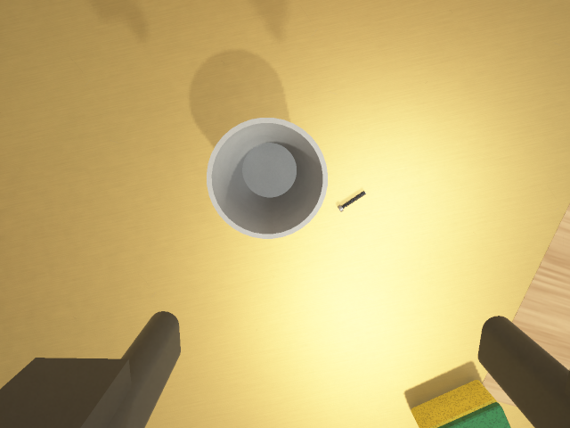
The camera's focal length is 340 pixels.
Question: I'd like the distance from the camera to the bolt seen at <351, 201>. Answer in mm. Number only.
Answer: 285

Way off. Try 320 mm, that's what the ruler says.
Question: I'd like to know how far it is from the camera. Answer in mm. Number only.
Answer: 320

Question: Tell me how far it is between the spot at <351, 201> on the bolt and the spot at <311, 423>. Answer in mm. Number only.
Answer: 246

